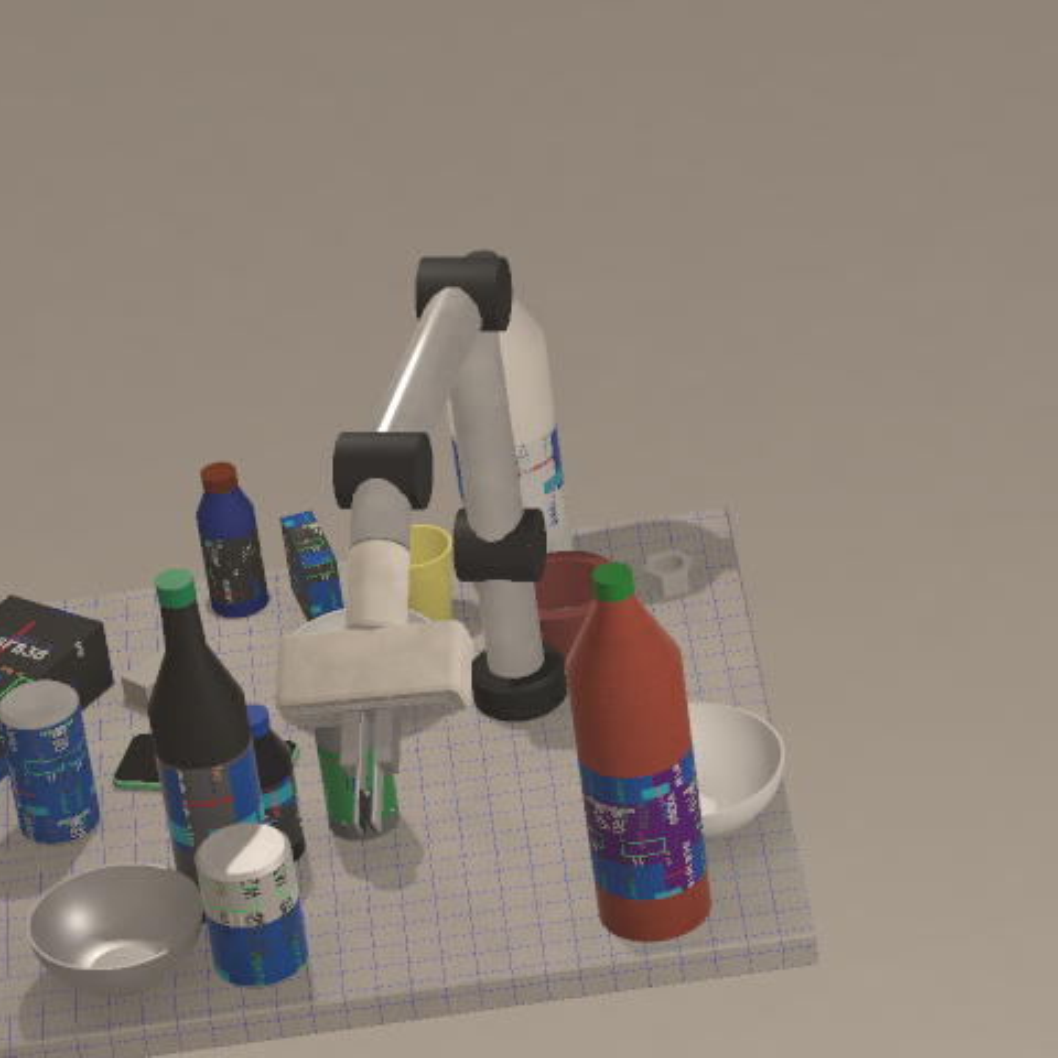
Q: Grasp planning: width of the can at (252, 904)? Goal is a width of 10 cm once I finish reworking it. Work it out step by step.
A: Distance from the camera ≈ 447.9 cm
Edge pixels: (206, 913), (297, 897)
Size in pixels = √((297 − 206)² + (913 − 897)²) = 92 px
Focal length ≈ 5850 px
True size = distance from the camera × size in pixels ÷ focal length = 447.9 × 92 ÷ 5850 = 7.0 cm
